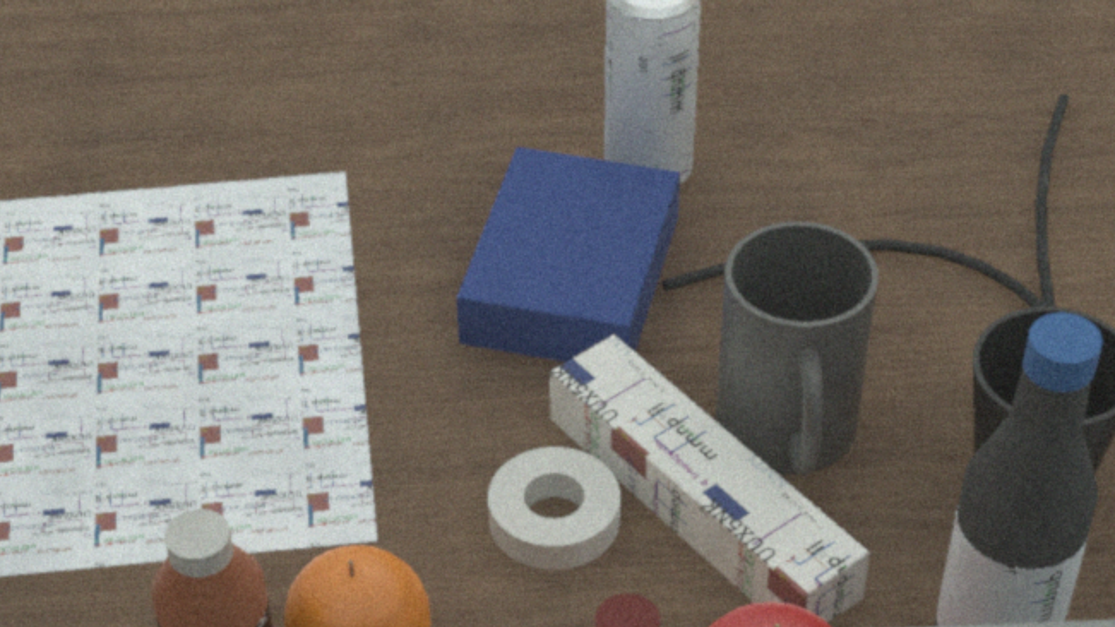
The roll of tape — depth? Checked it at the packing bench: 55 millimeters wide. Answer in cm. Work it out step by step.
Real span ≈ 5.5 cm, as given
Edge pixels: (488, 507), (619, 507)
Span in the image = 619 - 488 = 131 px
Focal length ≈ 2250 px
Depth = focal length × real span / span in the image = 2250 × 5.5 / 131 = 94.5 cm
